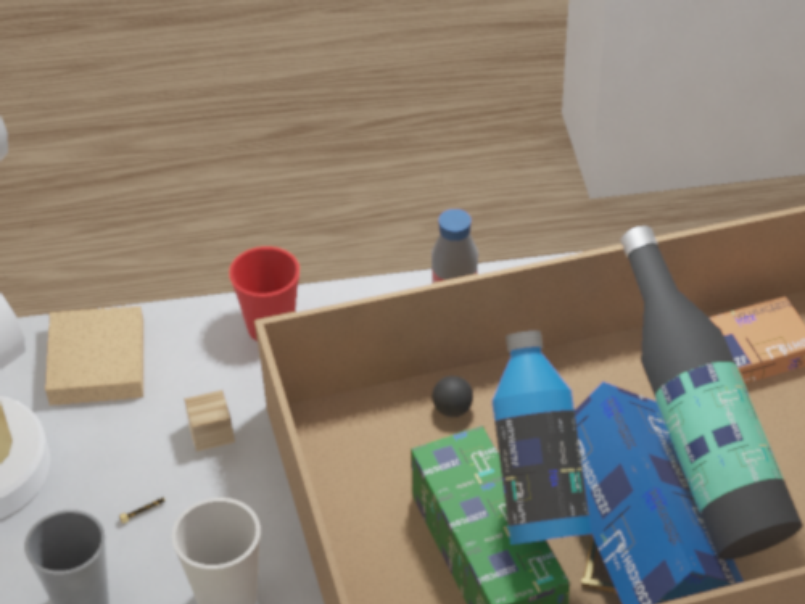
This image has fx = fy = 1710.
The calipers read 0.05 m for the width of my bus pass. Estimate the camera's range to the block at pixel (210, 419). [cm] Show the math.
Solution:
True size ~ 3.8 cm
Edge pixels: (188, 425), (229, 415)
Apparent size = sqrt((229 - 188)**2 + (425 - 415)**2) = 42 px
Distance = focal length * true size / apparent size = 1710 * 3.8 / 42 = 154.7 cm
